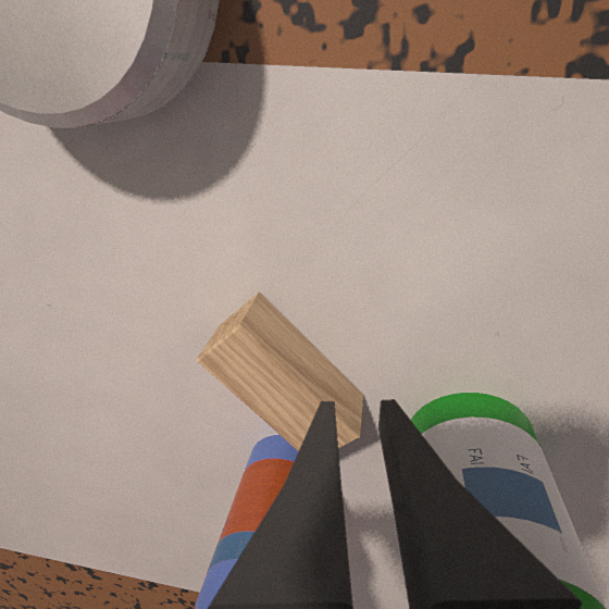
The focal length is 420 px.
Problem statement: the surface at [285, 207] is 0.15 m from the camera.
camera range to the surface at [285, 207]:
0.15 m
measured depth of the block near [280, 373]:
0.15 m
